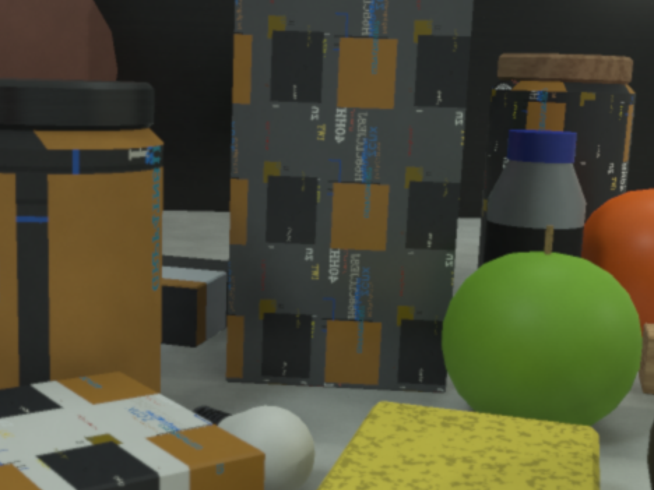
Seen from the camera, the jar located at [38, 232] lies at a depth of 30.6 centimeters.
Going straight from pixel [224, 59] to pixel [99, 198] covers 61.4 centimeters.
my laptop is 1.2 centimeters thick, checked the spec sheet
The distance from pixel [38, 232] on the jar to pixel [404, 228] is 15.1 centimeters.
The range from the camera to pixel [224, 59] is 90.8 centimeters.
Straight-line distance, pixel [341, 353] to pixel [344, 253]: 4.1 centimeters.
